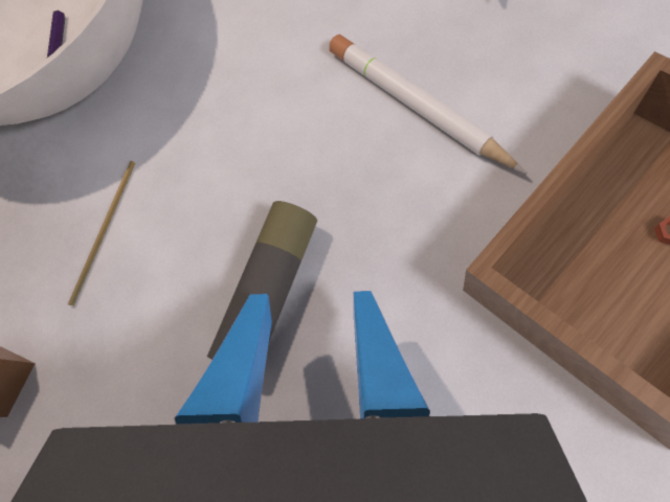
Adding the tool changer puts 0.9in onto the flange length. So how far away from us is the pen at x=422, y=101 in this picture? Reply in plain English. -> Seen from the camera, the pen at x=422, y=101 lies at a depth of 8.5in.
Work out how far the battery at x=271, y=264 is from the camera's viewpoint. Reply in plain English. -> The battery at x=271, y=264 is at a depth of 7.6in.
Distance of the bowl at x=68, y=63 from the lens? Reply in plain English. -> The camera sees the bowl at x=68, y=63 at a depth of 8.4in.
